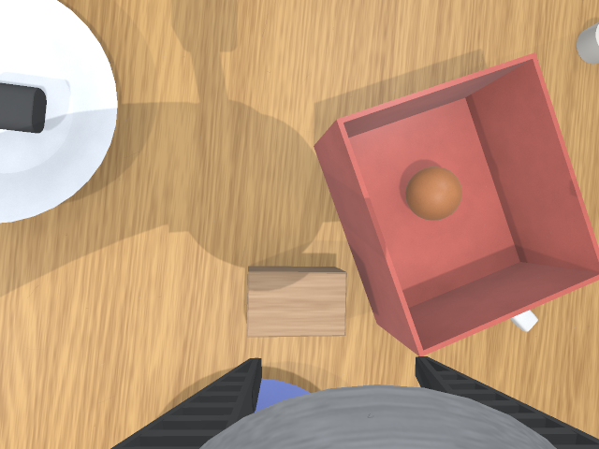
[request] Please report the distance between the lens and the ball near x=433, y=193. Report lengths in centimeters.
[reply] Depth: 28.8 centimetres.
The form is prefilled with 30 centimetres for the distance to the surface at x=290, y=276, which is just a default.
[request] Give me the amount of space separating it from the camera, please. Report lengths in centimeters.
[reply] I'd say 27.8 centimetres.
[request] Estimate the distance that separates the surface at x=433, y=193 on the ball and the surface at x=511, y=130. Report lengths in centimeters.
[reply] Estimated: 8 centimetres.
